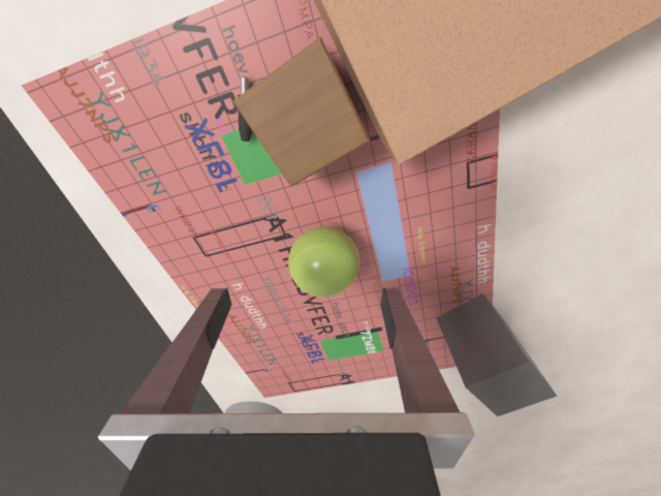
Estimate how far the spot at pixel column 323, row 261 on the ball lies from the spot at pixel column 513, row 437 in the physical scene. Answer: Looks like 0.5 metres.
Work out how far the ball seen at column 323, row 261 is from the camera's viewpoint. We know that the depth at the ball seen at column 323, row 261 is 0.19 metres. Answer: That's given as 0.19 metres.
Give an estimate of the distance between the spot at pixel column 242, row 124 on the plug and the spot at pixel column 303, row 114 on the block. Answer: It comes to 0.063 metres.
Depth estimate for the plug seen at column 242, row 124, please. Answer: 0.181 metres.
